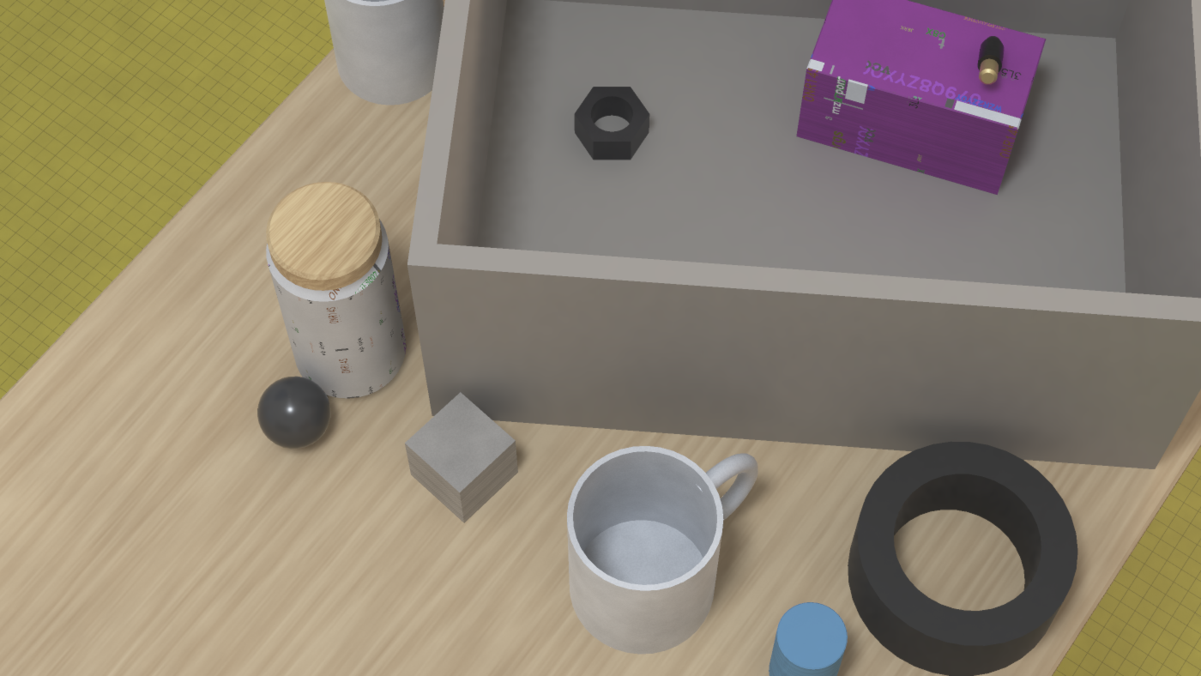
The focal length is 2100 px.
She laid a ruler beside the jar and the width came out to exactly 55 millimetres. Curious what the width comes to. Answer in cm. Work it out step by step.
Physical span ≈ 5.5 cm (given)
So the width is 5.5 cm.
